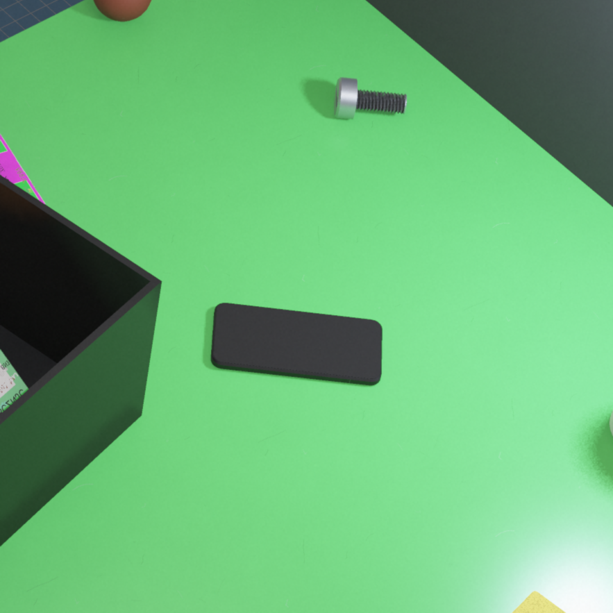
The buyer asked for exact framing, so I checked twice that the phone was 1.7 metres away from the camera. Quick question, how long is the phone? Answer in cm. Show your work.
Depth = 170.0 cm, as given
Edge pixels: (213, 334), (381, 353)
Span in the image = sqrt((381 - 213)^2 + (353 - 334)^2) = 169 px
Focal length ≈ 2810 px
Actual span = depth * span in the image / focal length = 170.0 * 169 / 2810 = 10.2 cm
